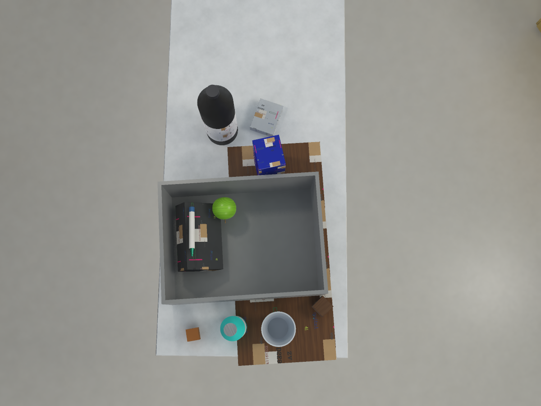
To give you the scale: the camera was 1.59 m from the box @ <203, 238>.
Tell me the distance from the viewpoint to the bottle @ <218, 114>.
1.47 m
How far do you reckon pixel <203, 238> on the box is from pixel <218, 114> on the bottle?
0.33 m
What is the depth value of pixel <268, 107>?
1.71 m
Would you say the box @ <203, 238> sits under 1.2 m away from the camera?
no
